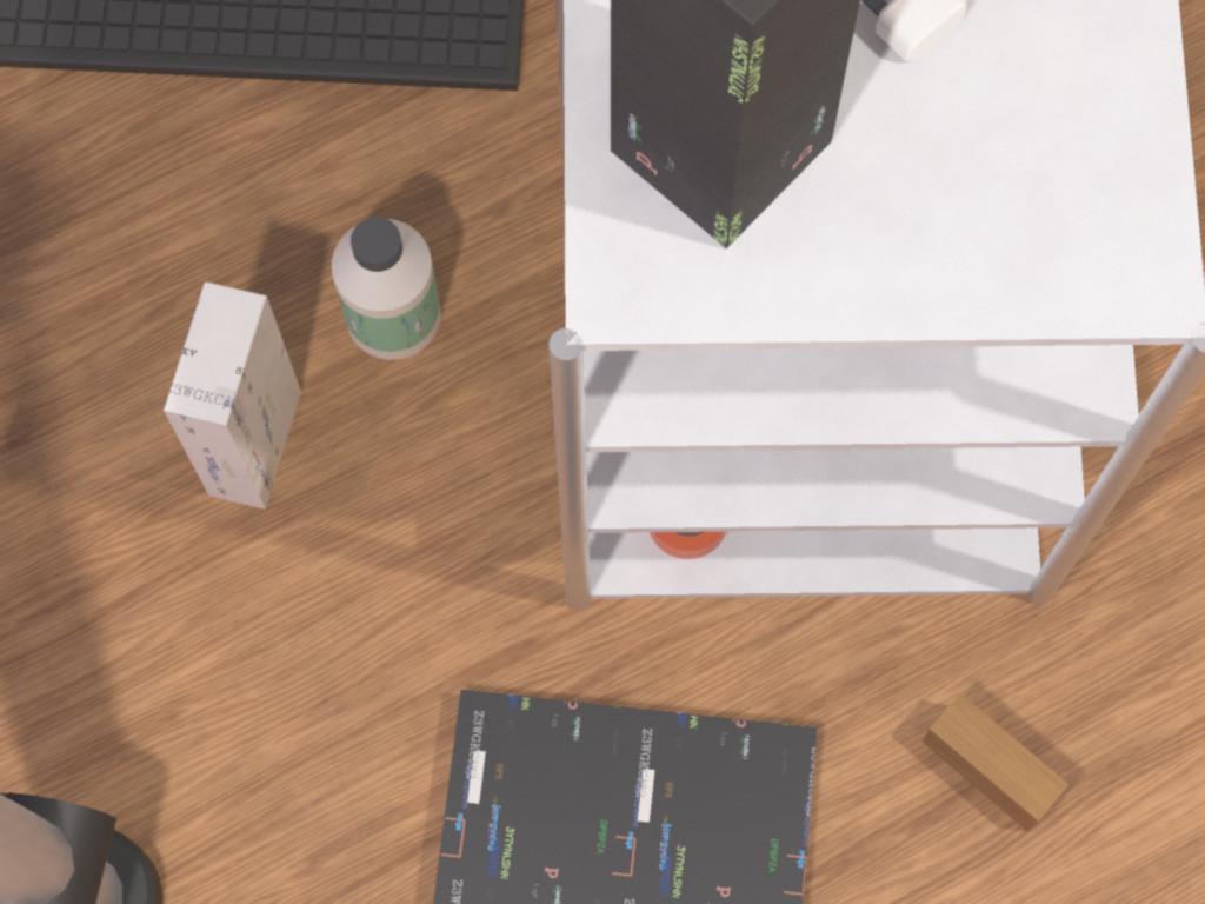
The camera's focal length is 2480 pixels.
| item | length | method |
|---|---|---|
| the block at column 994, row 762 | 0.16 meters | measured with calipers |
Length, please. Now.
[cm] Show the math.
True size = 16.0 cm, as given
So the length is 16.0 cm.
